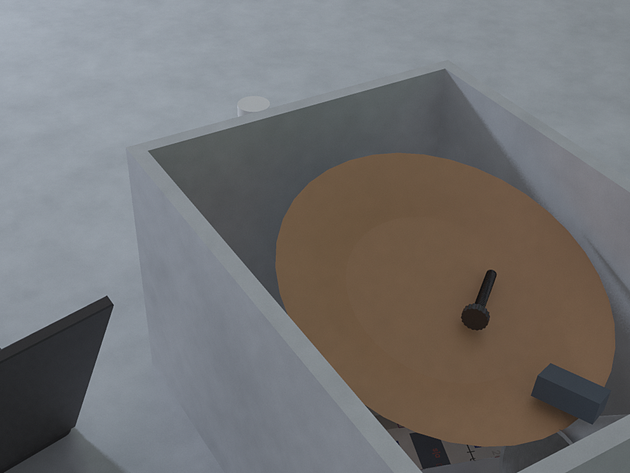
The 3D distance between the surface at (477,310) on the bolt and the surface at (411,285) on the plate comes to 52 mm.
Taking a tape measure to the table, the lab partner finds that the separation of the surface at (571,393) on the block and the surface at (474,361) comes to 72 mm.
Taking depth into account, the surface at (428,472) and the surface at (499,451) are 59 mm apart.
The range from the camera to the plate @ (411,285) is 703 mm.
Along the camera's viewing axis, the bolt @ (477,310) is 677 mm out.
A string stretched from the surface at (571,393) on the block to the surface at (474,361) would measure 72 mm.
